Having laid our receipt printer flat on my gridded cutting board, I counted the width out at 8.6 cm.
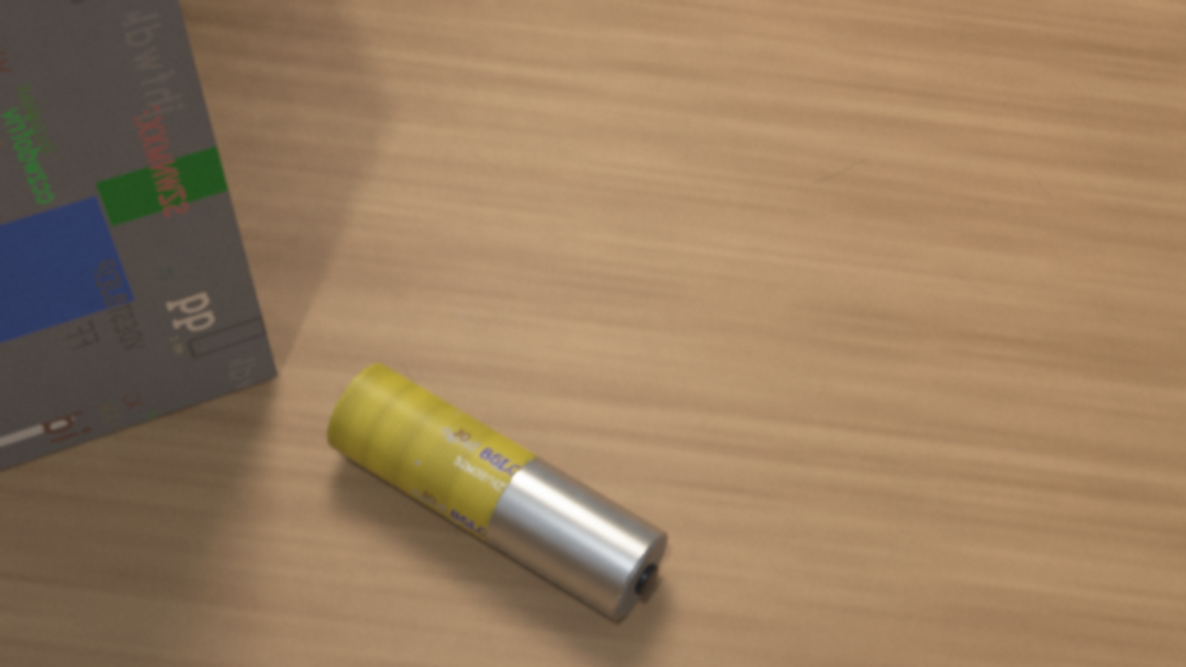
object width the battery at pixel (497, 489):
1.4 cm.
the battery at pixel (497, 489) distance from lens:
26.2 cm.
